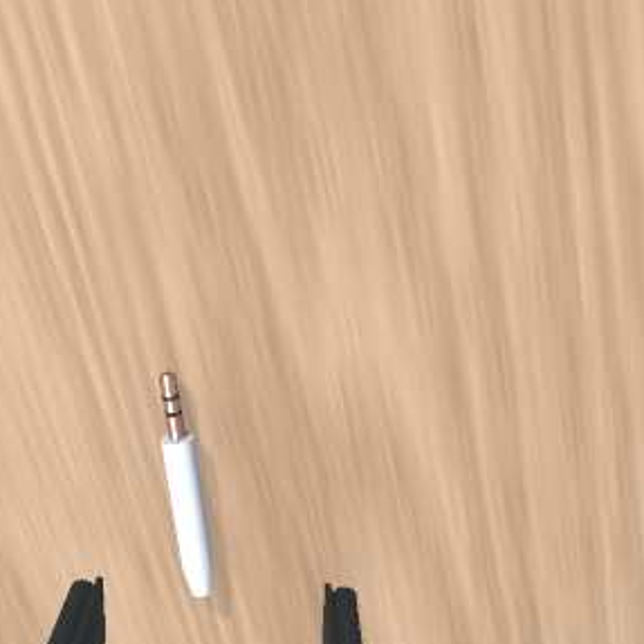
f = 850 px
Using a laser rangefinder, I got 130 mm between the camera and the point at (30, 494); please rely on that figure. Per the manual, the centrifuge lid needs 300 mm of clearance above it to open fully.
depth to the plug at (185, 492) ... 125 mm
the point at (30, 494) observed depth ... 130 mm
